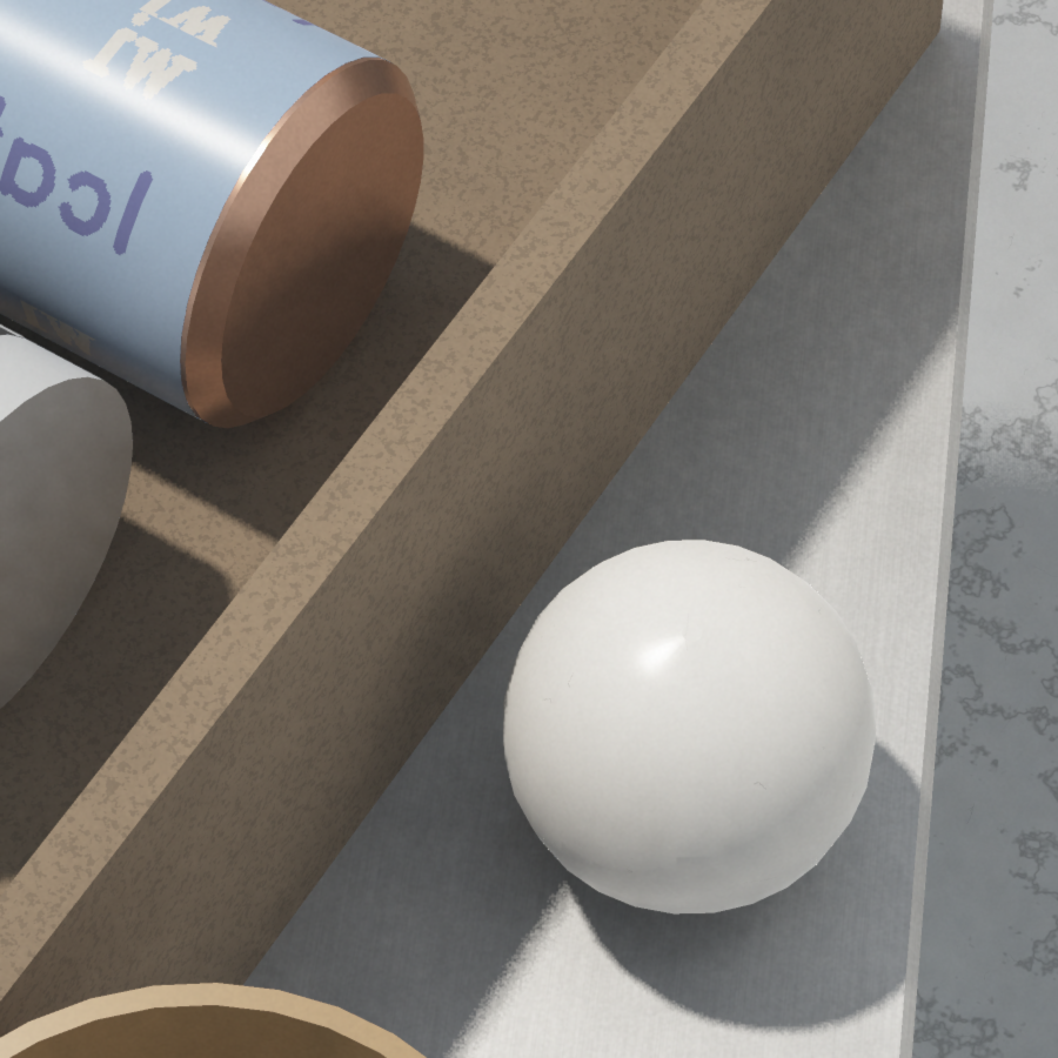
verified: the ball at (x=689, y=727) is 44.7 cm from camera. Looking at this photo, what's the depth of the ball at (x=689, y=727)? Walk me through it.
Distance ≈ 44.7 cm (your figure)
There's nothing to calculate: the depth is 44.7 cm.
